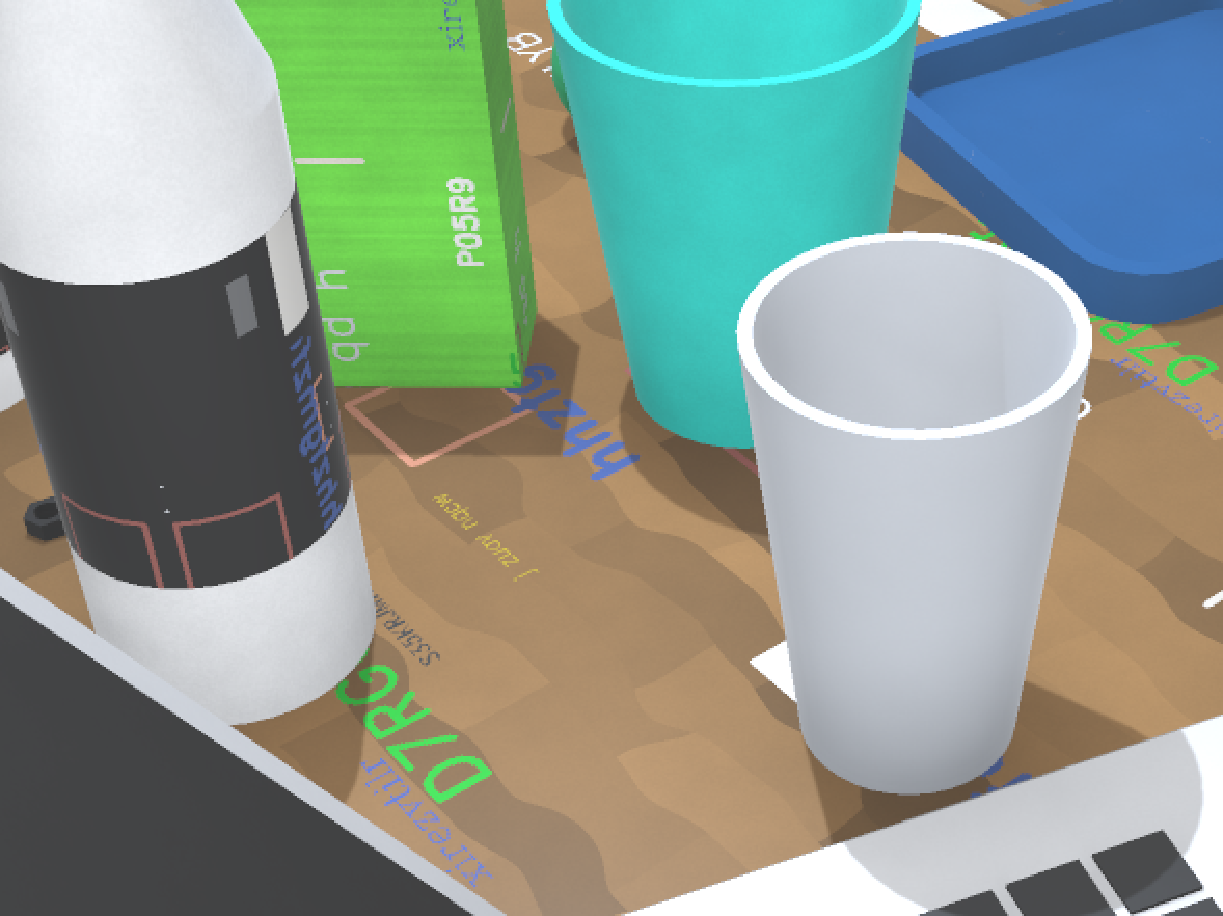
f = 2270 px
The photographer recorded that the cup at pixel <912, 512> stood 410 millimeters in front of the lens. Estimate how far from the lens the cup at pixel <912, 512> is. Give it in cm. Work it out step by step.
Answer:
Distance from the camera = 41.0 cm (from the question)
There's nothing to calculate: the depth is 41.0 cm.
